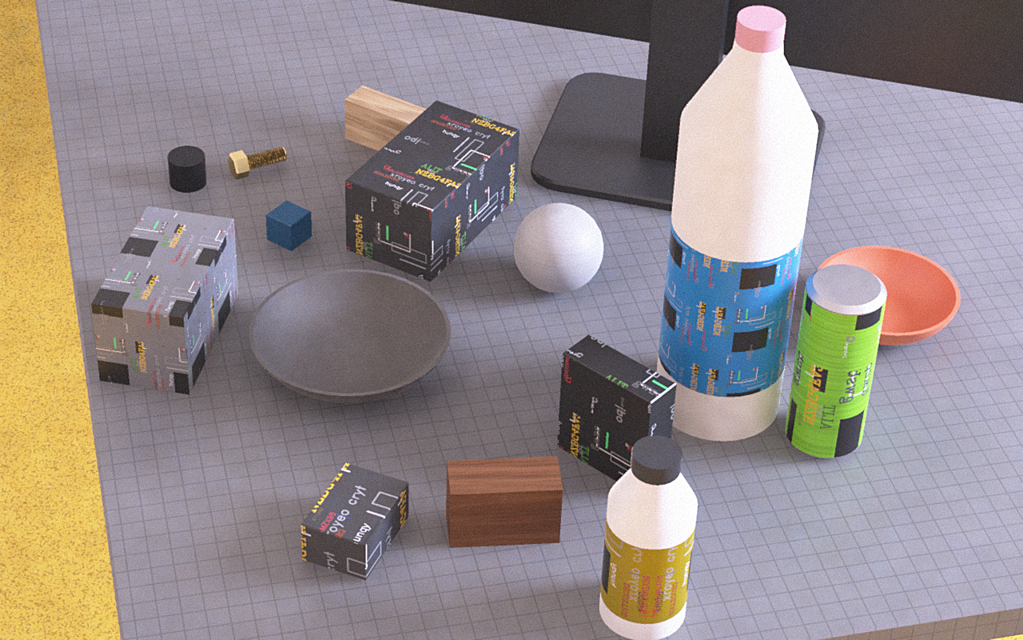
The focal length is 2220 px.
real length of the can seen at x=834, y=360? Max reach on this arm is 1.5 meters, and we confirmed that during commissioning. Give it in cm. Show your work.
Depth ≈ 148.9 cm
Edges: (818, 458), (850, 264)
Apparent span = √((850 − 818)² + (458 − 264)²) = 197 px
Actual span = depth × apparent span / focal length = 148.9 × 197 / 2220 = 13.2 cm
